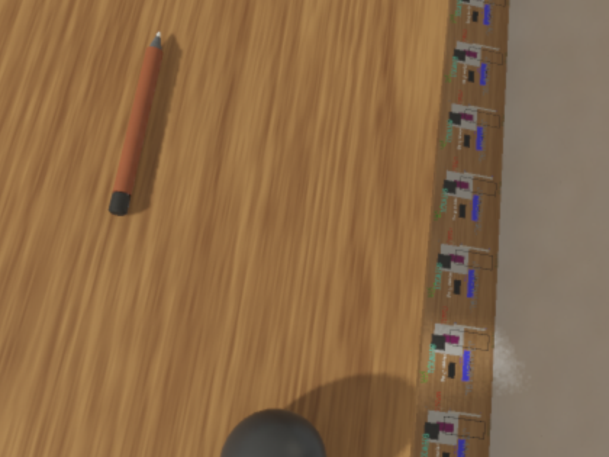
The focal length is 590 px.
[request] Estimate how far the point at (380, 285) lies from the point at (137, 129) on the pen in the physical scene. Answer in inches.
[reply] I'd say 5.4 in.
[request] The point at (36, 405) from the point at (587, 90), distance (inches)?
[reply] I'd say 34.4 in.
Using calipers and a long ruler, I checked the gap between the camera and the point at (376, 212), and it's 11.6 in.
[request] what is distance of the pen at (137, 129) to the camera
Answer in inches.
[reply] 11.3 in.
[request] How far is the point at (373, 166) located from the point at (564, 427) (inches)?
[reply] Straight line: 25.9 in.
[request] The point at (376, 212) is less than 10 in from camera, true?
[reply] nope
